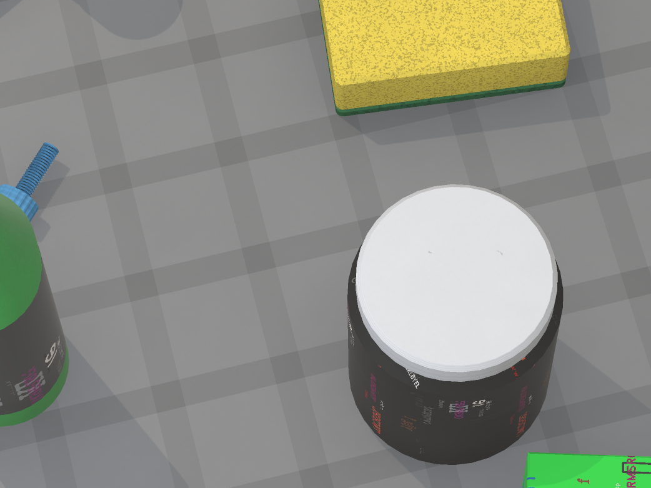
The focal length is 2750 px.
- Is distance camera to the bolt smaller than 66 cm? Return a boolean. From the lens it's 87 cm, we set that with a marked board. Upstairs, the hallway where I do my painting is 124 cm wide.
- false
